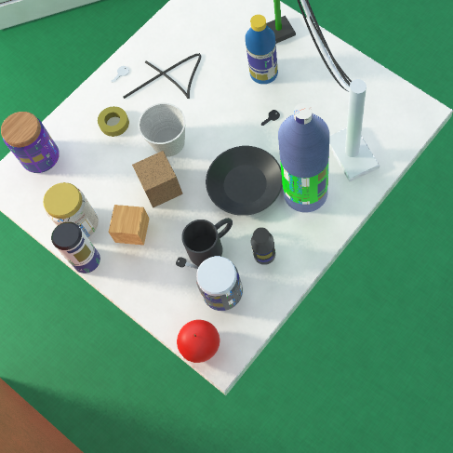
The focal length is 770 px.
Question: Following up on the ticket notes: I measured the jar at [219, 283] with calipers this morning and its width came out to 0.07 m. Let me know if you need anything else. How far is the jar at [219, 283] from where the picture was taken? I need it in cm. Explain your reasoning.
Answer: True span = 7.0 cm (your figure)
Edges: (199, 290), (239, 276)
Span in the image = √((239 − 199)² + (290 − 276)²) = 42 px
Depth = focal length × true span / span in the image = 770 × 7.0 / 42 = 128.3 cm
